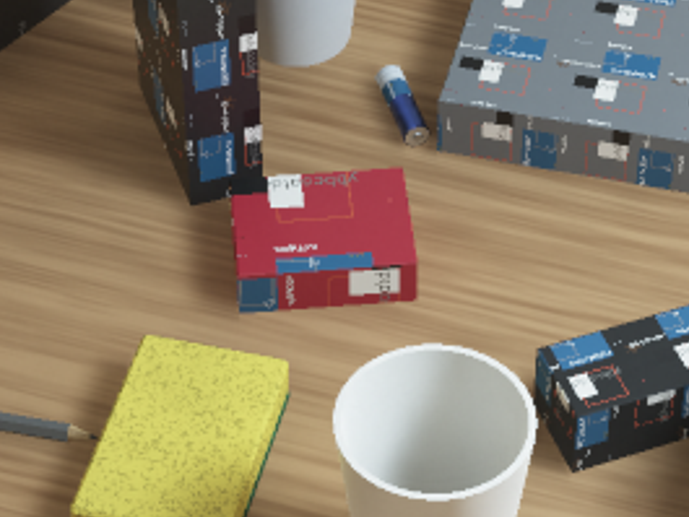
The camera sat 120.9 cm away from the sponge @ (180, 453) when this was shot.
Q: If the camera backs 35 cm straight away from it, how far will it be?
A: 155.9 cm
